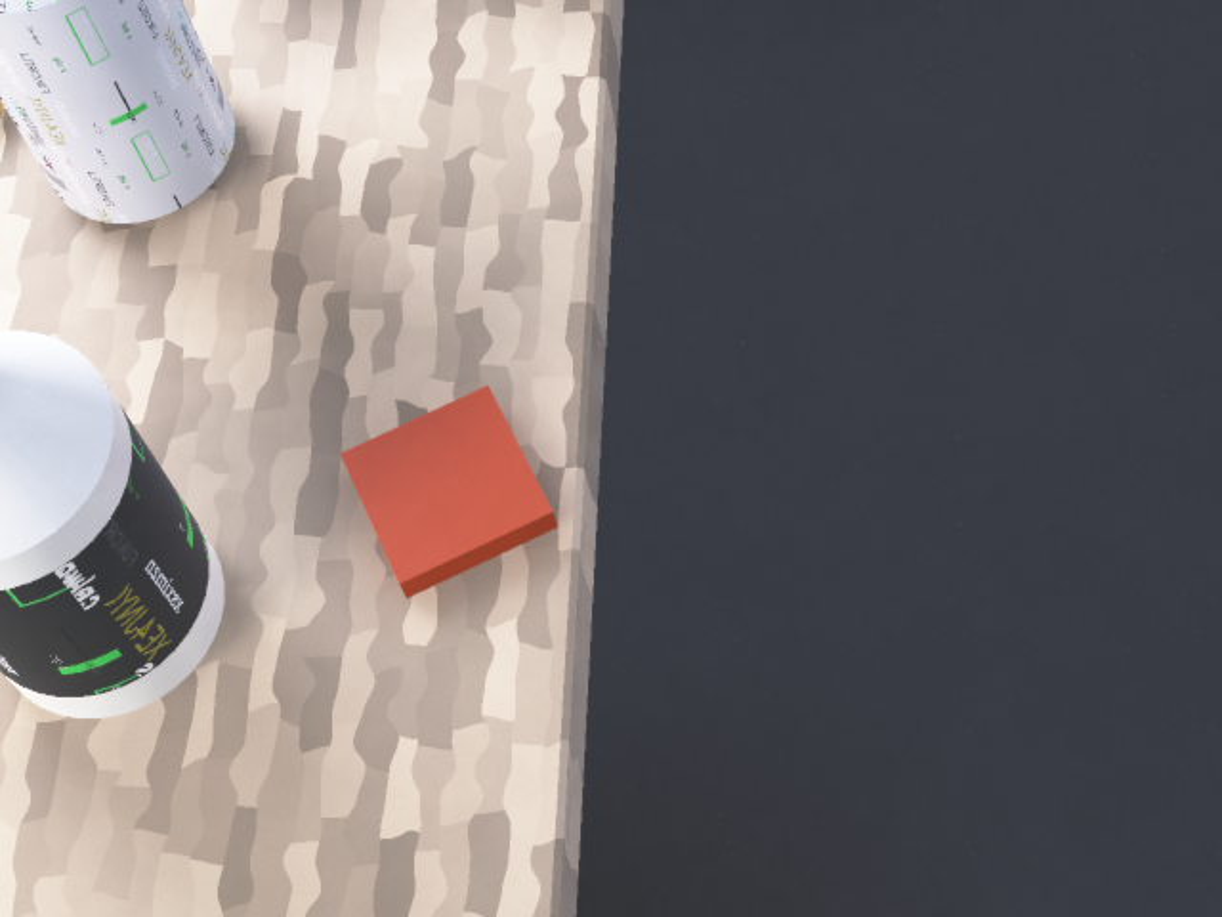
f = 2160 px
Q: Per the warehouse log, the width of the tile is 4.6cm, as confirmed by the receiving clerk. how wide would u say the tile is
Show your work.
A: Actual size = 4.6 cm, as given
So the width is 4.6 cm.
